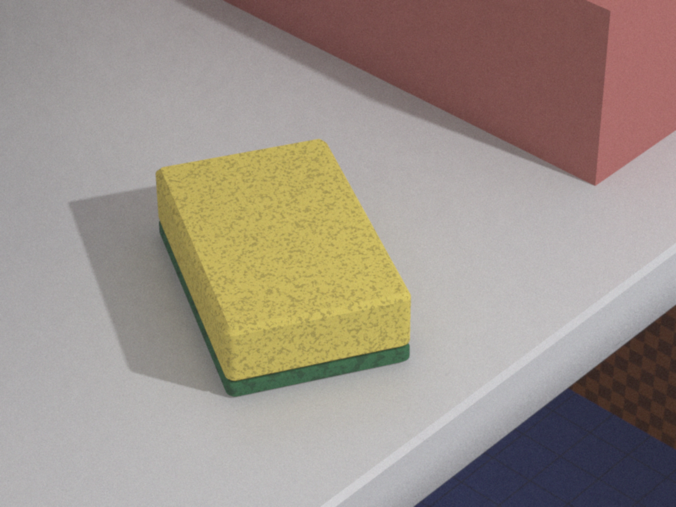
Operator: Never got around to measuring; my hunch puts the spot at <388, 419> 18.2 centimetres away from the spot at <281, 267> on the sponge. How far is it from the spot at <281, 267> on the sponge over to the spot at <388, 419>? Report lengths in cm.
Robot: 6.2 cm or so.
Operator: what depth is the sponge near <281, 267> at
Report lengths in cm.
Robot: Approximately 69 cm.
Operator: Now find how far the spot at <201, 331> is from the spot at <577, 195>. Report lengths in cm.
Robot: Approximately 15.6 cm.
